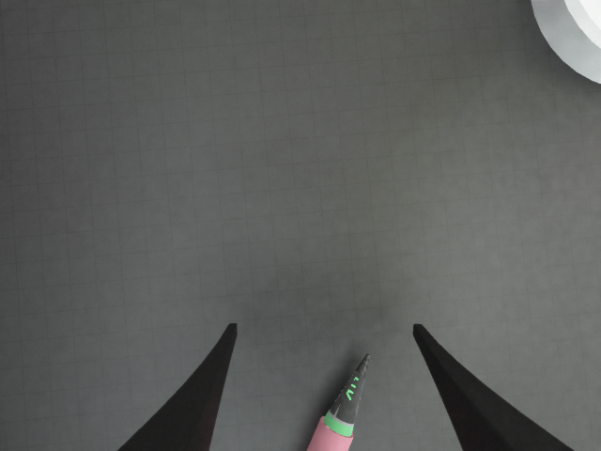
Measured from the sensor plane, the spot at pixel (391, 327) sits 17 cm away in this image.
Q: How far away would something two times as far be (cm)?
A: 34 cm.
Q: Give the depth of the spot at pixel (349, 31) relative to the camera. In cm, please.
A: ~17.4 cm.
